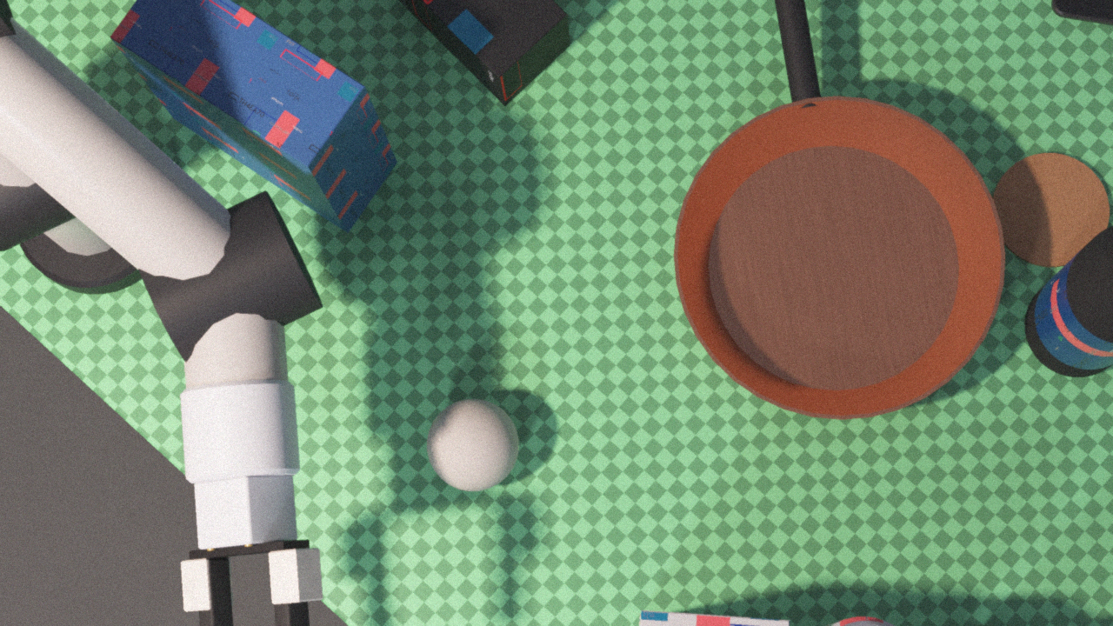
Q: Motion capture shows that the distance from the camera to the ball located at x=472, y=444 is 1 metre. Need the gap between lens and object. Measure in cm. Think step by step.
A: Distance from the camera ≈ 100.0 cm (from the question)
So the depth is 100.0 cm.
